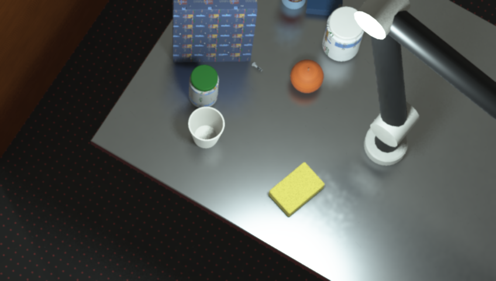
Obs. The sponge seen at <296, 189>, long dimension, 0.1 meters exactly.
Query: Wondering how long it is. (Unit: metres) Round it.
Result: 0.1 meters.
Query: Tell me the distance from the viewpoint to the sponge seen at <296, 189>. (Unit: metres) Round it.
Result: 3.1 meters.
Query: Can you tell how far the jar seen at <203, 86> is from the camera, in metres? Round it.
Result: 3.1 meters.
